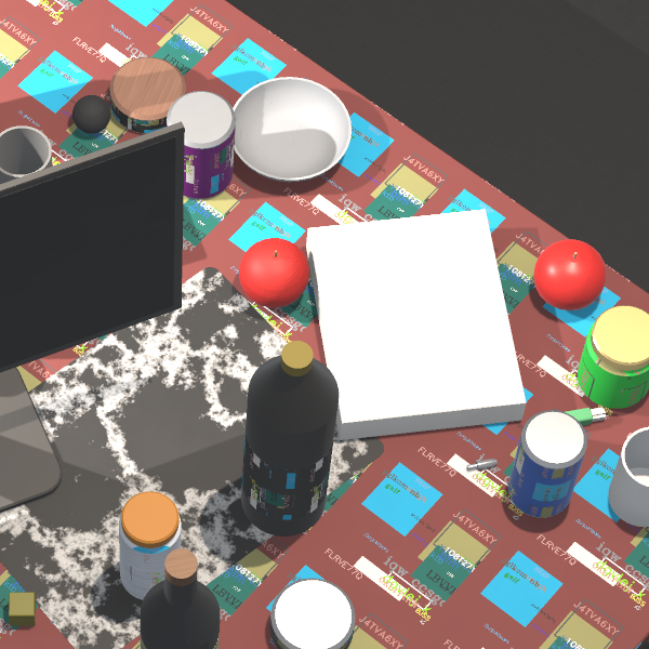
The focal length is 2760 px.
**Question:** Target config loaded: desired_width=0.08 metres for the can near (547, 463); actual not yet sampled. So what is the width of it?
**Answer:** about 0.06 metres

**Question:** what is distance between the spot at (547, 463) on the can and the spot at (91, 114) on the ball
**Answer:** about 0.67 metres

